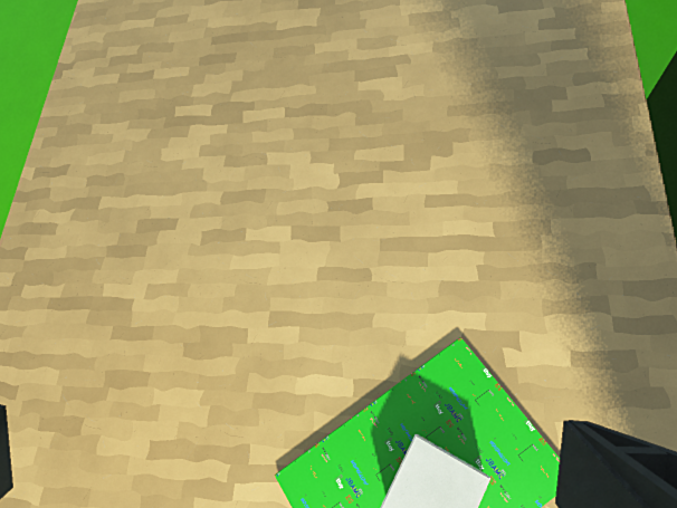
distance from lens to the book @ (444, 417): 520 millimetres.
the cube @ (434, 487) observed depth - 431 millimetres.
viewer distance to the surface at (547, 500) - 474 millimetres.
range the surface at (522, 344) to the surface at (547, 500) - 161 millimetres.
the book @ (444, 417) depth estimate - 520 millimetres.
